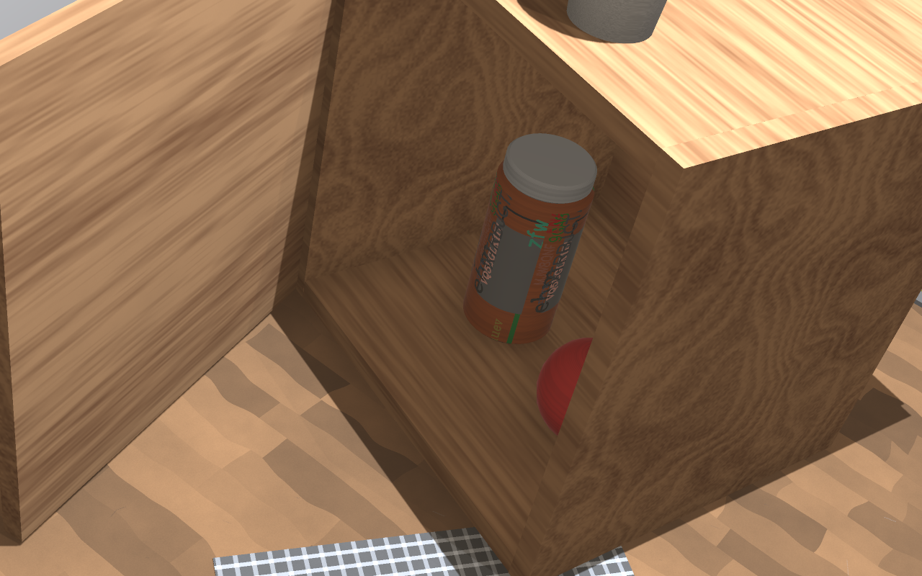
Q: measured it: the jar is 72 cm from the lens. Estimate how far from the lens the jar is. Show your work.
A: Distance from the camera ~ 72.0 cm (from the question)
Answer: 72.0 cm
